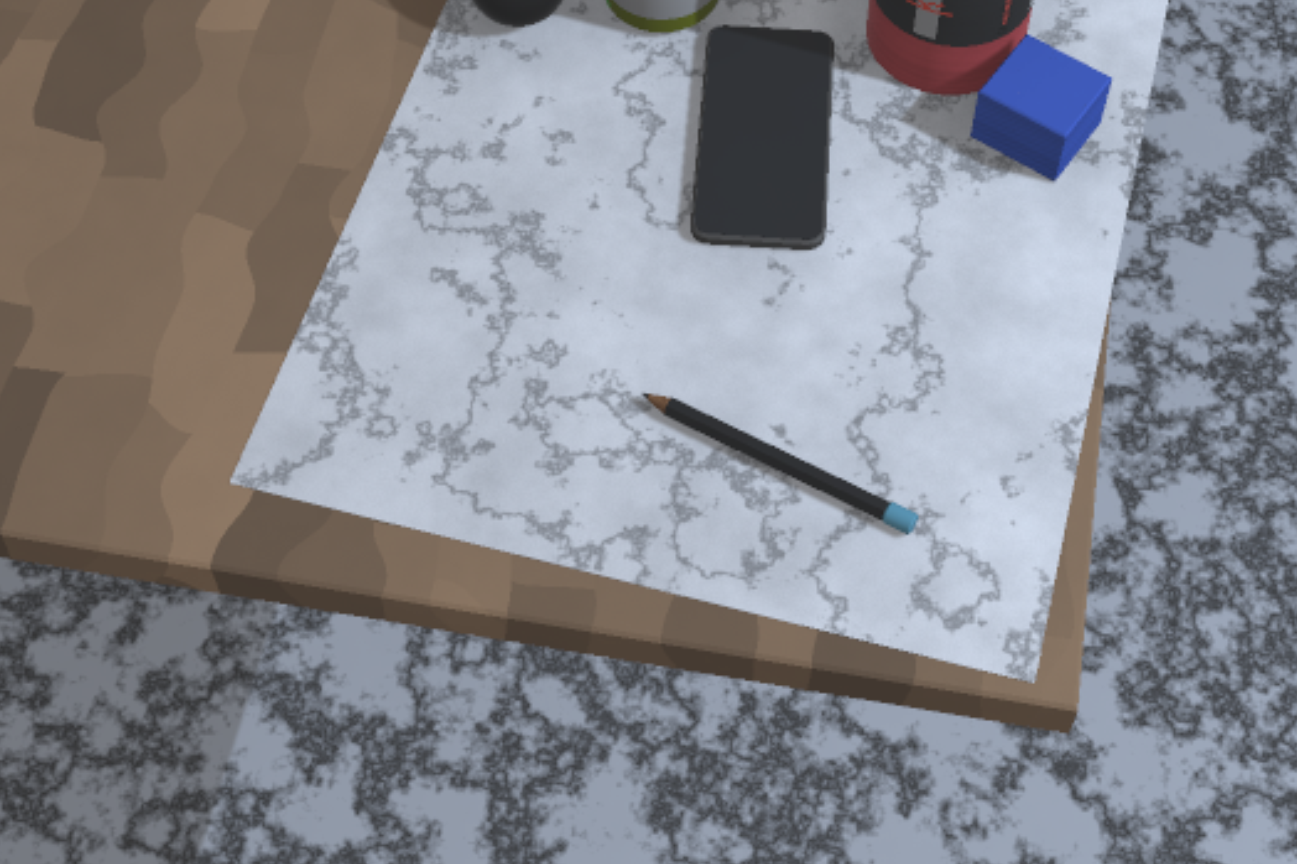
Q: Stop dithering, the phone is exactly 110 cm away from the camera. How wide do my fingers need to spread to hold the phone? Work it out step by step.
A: Distance from the camera = 110.0 cm, as given
Endpoints: (698, 133), (827, 141)
Size in pixels = √((827 - 698)² + (141 - 133)²) = 129 px
Focal length ≈ 2110 px
Real size = distance from the camera · size in pixels / focal length = 110.0 · 129 / 2110 = 6.7 cm
